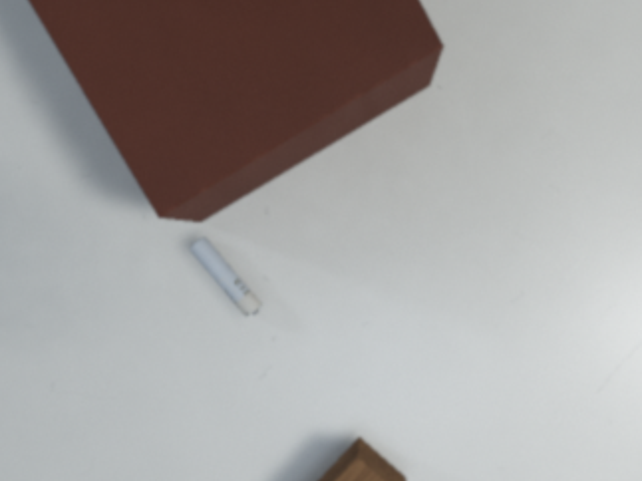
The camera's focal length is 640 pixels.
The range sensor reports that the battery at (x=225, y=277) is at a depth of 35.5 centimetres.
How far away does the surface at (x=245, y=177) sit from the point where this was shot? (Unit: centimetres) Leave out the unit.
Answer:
31.8
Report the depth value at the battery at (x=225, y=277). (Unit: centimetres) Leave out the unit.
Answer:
35.5
